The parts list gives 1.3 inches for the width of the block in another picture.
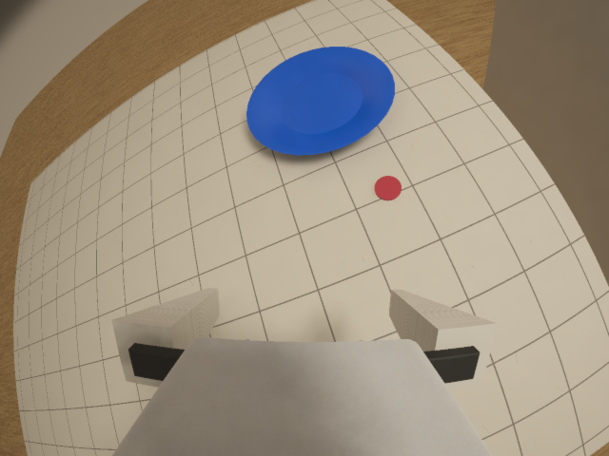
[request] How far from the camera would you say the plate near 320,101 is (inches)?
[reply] 13.4 inches
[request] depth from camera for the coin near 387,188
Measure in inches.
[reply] 11 inches
